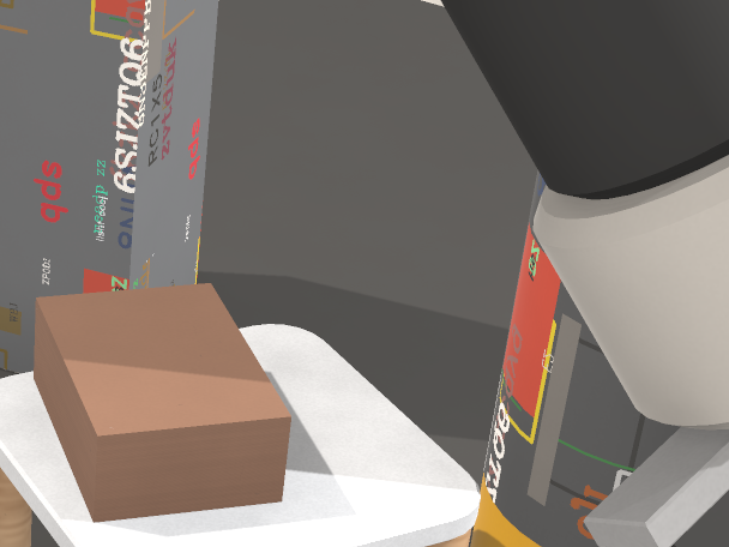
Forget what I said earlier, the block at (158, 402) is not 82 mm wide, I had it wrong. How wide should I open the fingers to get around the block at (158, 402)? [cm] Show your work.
Depth ≈ 50.4 cm
Endpoints: (48, 412), (272, 387)
Size in the image = √((272 - 48)² + (412 - 387)²) = 225 px
Focal length ≈ 1940 px
True size = depth × size in the image / focal length = 50.4 × 225 / 1940 = 5.8 cm
